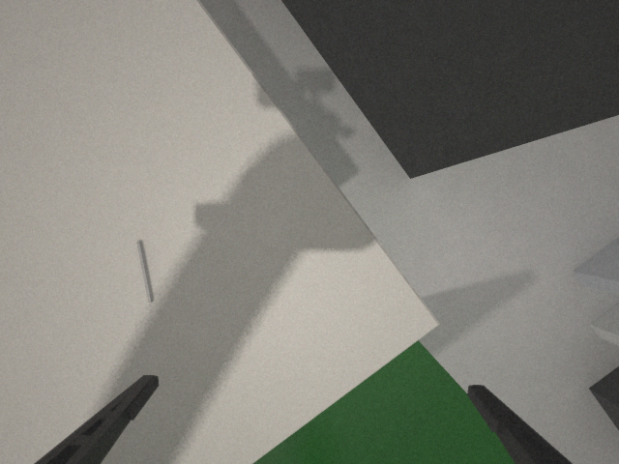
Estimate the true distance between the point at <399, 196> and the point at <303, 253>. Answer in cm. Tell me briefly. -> The straight-line distance between the point at <399, 196> and the point at <303, 253> is 94.3 cm.
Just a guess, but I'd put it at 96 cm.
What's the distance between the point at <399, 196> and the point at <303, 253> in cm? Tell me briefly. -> A string stretched from the point at <399, 196> to the point at <303, 253> would measure 94.3 cm.
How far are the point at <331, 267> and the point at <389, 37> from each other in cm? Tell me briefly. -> Taking depth into account, the point at <331, 267> and the point at <389, 37> are 65.5 cm apart.
